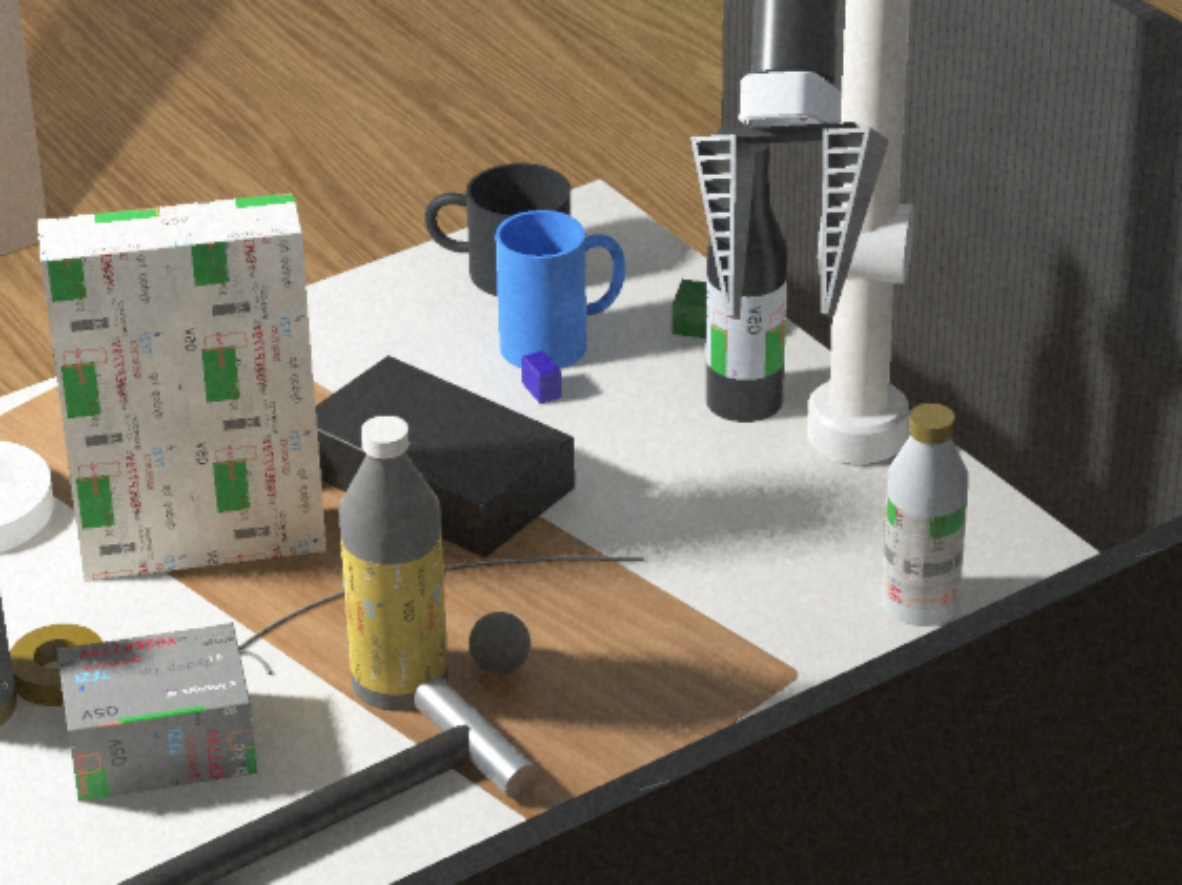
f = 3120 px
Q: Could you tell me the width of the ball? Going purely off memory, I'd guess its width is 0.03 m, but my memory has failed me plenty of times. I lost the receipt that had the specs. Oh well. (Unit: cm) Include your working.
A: Depth ≈ 213.3 cm
Edges: (470, 643), (528, 643)
Size in the image = 528 - 470 = 58 px
Actual size = depth · size in the image / focal length = 213.3 · 58 / 3120 = 4.0 cm
